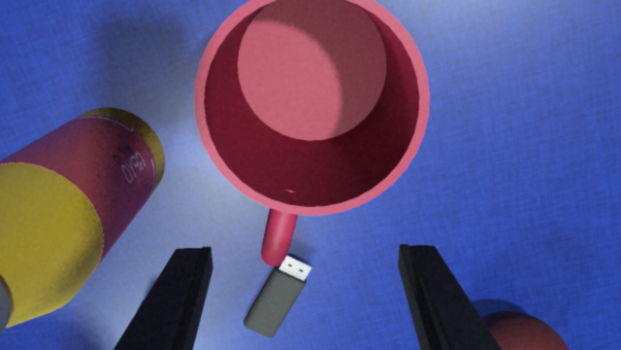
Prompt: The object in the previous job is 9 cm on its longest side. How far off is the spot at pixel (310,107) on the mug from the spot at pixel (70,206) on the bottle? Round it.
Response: roughly 11 cm

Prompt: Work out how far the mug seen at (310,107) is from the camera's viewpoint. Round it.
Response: roughly 24 cm

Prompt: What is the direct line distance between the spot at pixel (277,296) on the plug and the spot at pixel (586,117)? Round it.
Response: roughly 17 cm

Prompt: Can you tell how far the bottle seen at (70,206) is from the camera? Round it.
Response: roughly 16 cm

